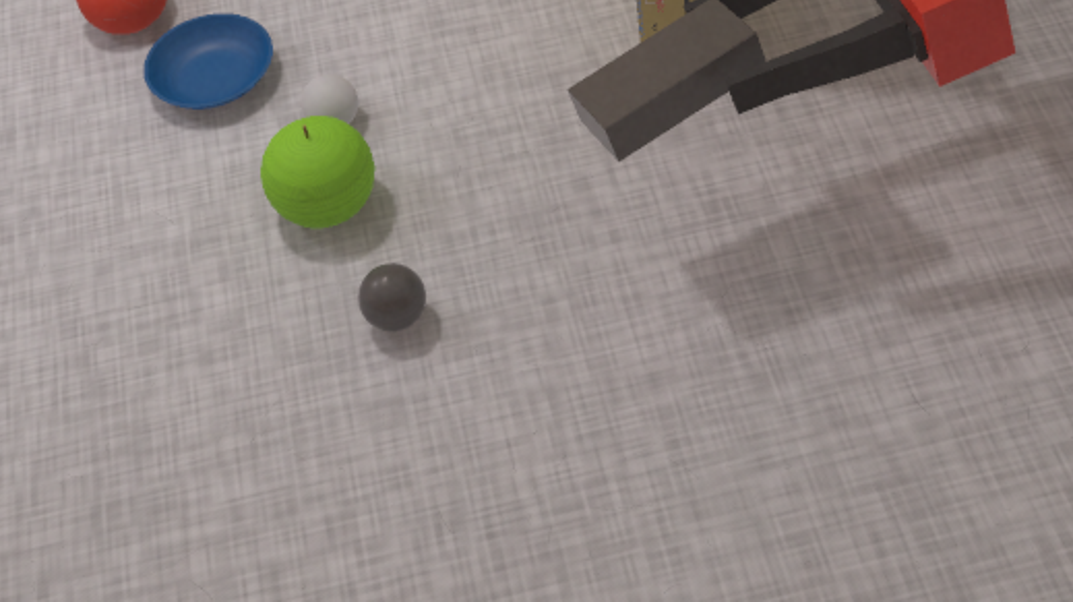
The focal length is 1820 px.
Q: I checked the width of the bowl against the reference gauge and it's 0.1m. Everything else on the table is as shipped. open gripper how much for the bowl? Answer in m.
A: 0.1
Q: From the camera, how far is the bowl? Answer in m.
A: 1.4
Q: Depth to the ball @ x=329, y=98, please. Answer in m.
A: 1.3
